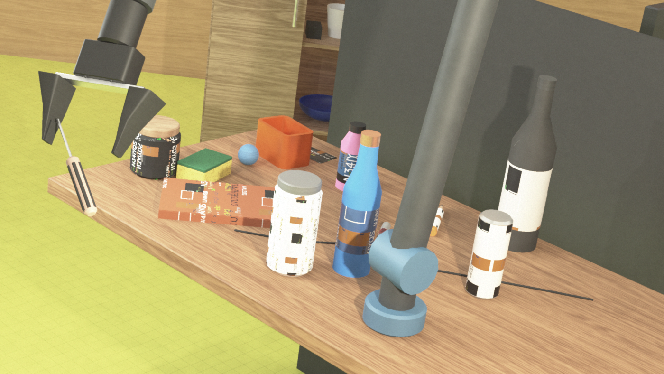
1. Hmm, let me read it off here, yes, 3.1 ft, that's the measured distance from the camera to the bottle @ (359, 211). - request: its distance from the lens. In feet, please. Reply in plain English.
The bottle @ (359, 211) is at a depth of 3.1 ft.
